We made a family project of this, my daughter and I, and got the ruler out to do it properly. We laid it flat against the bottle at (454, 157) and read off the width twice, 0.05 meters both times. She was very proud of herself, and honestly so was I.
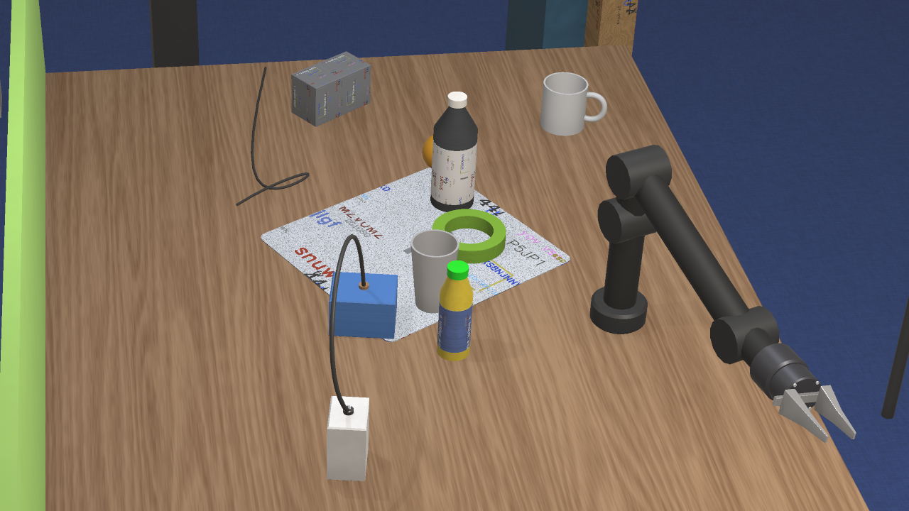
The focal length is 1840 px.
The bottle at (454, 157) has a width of 0.05 meters.
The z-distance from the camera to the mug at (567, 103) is 2.25 meters.
